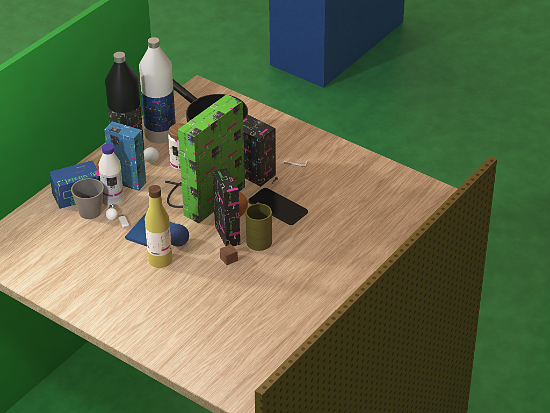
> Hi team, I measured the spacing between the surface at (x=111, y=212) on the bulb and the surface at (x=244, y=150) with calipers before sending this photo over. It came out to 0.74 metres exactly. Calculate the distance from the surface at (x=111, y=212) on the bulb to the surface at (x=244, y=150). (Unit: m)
0.74 metres
